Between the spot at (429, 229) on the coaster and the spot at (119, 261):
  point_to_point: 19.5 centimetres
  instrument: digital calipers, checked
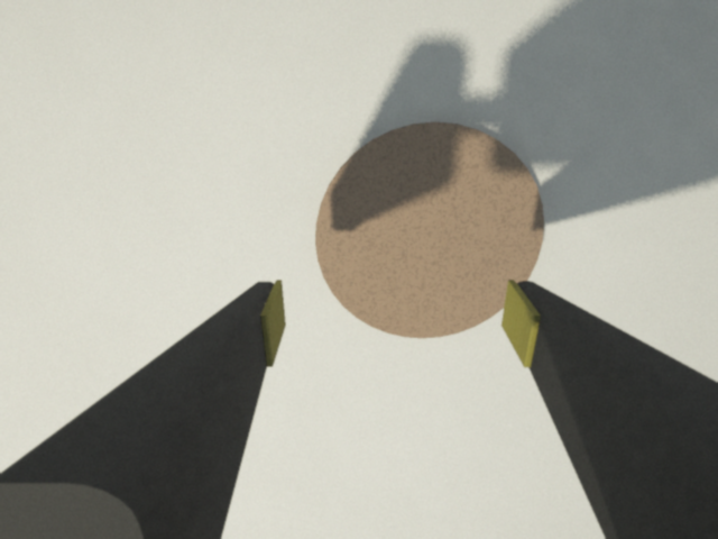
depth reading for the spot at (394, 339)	29.1 centimetres.
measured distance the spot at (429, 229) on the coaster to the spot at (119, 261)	19.5 centimetres.
